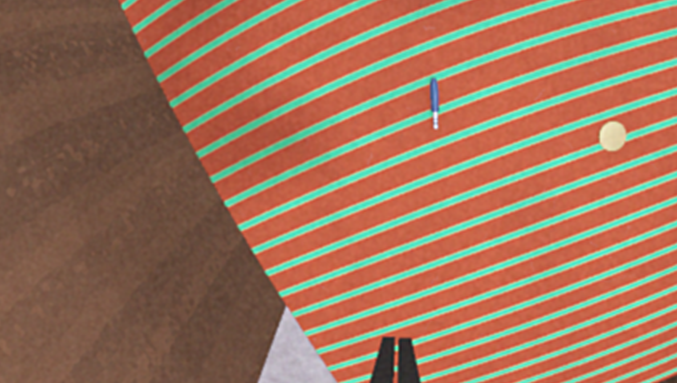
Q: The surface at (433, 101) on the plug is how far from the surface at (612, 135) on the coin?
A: 15.4 cm
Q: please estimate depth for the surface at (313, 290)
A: 41.9 cm
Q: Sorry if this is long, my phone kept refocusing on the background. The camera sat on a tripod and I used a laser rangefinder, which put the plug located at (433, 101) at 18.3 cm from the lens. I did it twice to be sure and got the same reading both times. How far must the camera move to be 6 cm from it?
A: 12.3 cm
